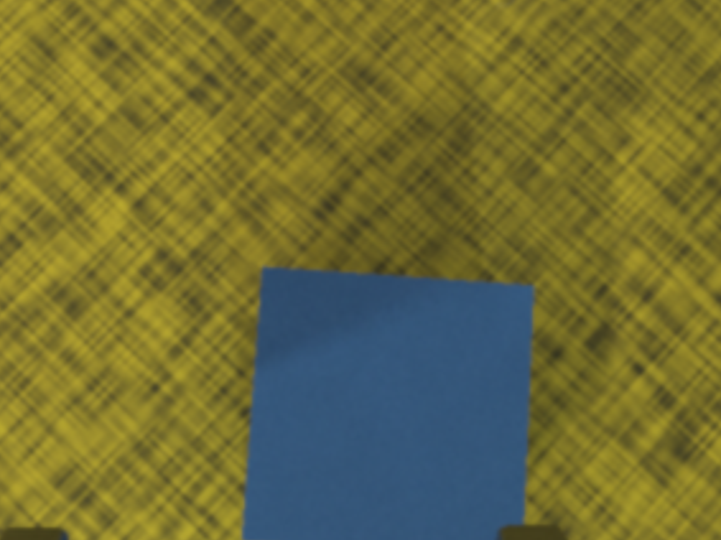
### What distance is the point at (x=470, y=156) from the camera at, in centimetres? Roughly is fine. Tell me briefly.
The point at (x=470, y=156) sits 24 centimeters from the camera.

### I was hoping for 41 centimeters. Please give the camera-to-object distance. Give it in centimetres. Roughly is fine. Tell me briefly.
The point at (x=470, y=156) has a depth from the camera of 24 centimeters.

